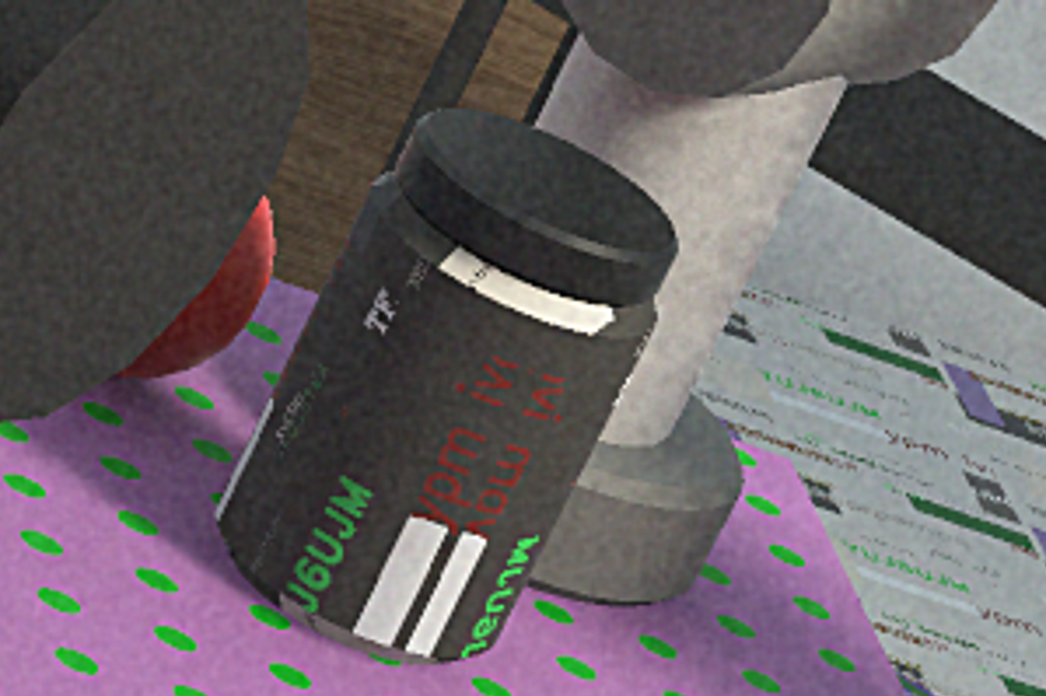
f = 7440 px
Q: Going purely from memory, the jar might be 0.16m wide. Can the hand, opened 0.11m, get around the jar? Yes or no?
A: Yes
